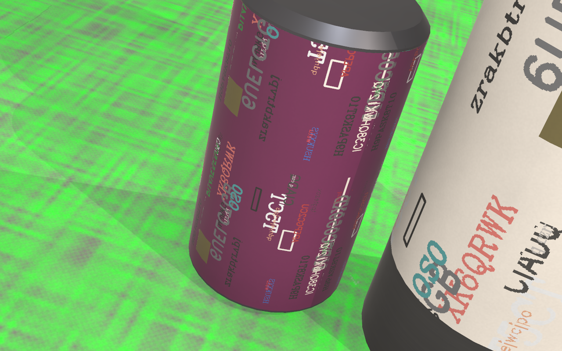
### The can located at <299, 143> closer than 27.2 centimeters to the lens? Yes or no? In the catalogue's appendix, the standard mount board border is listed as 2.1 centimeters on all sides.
yes

